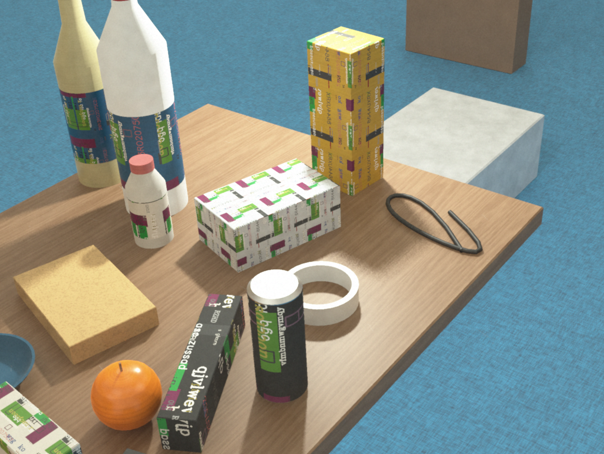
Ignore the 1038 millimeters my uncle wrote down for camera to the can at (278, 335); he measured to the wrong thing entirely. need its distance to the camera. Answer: 780 millimeters
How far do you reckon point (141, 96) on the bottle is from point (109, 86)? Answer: 43 millimeters
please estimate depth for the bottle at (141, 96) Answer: 1039 millimeters
